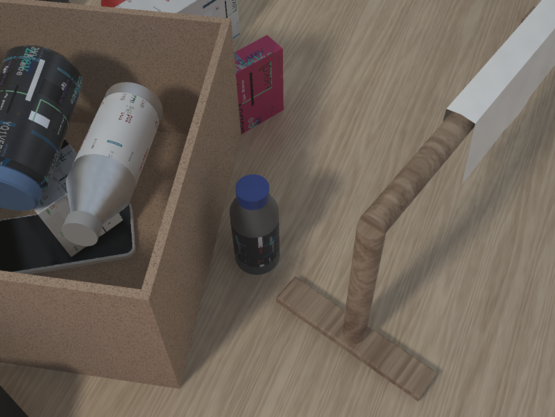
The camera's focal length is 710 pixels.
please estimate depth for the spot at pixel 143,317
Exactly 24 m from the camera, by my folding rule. About 0.524 m, going by the photo. Is 24 m a typo?
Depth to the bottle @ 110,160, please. 0.601 m
